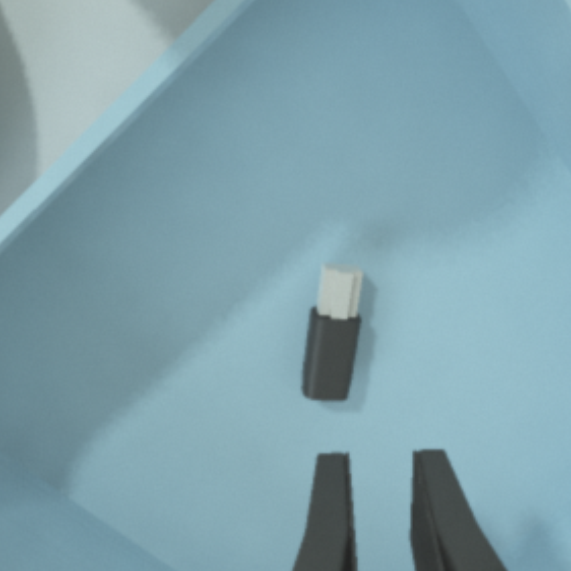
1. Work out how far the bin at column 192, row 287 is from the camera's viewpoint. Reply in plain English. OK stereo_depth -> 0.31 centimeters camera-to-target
That 0.31 centimeters doesn't fit this picture. I'd estimate 19.8 centimeters.
